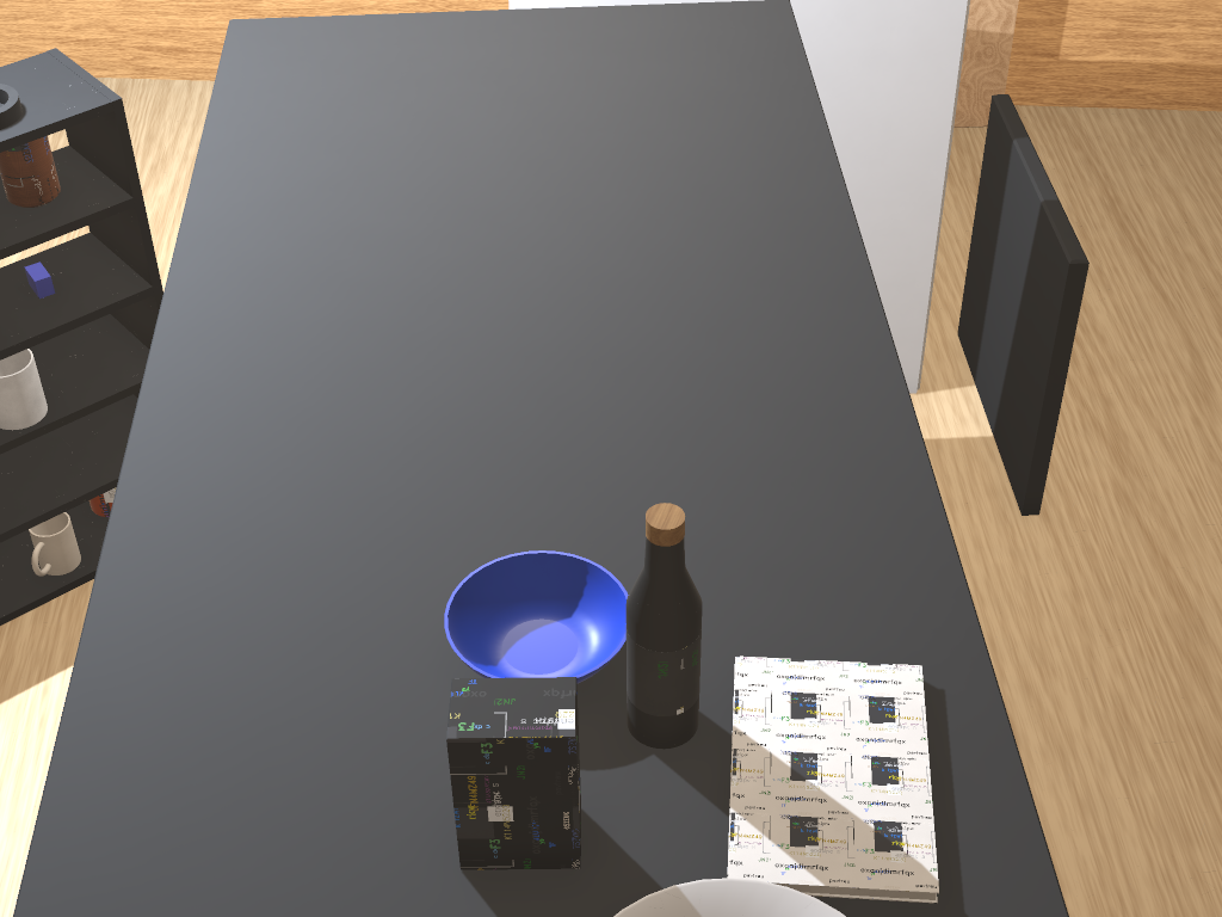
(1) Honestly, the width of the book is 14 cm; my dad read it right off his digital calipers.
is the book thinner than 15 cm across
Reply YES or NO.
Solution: YES
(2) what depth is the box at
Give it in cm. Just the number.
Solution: 112
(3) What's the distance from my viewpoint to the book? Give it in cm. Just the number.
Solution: 123
